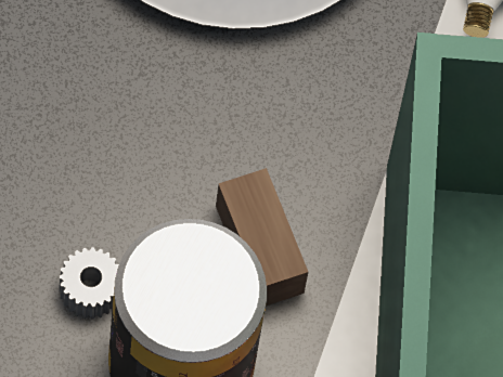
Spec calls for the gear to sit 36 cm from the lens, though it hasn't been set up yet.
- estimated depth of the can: 208 cm
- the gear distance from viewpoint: 219 cm
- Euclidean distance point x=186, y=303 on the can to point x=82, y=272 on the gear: 12 cm
